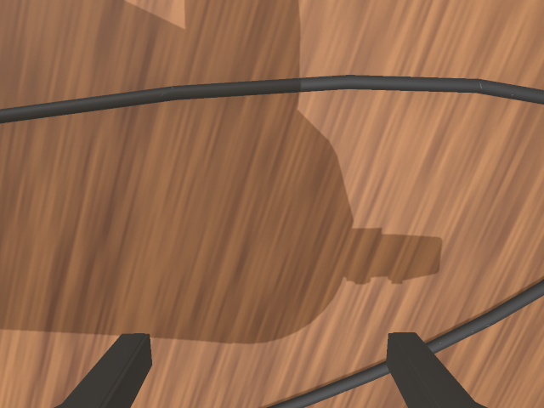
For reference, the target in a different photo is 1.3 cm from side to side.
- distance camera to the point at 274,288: 15.3 cm
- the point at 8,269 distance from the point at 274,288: 12.1 cm
